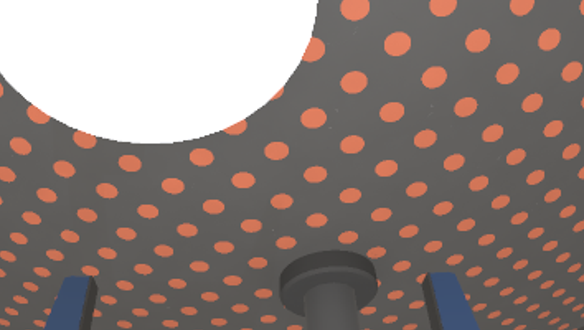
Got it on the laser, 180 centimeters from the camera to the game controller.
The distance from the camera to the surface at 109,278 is 45 centimeters.
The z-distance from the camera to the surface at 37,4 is 25 centimeters.
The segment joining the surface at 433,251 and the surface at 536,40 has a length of 22 centimeters.
